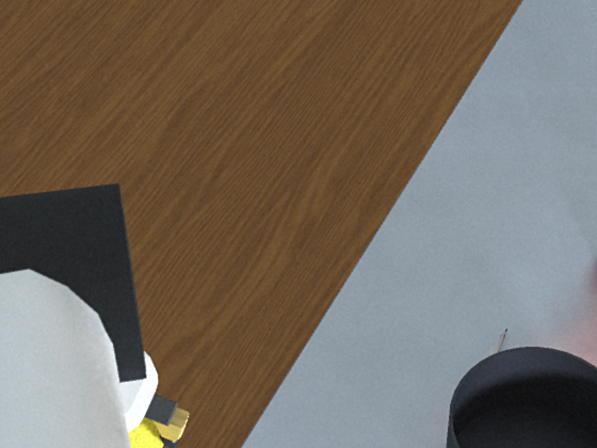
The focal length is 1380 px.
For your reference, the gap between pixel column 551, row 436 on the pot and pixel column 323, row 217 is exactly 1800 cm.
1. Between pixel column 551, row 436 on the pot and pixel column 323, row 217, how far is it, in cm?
1800 cm can't be right. It looks like about 138.9 cm.
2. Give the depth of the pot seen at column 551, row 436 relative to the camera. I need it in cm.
133.6 cm.
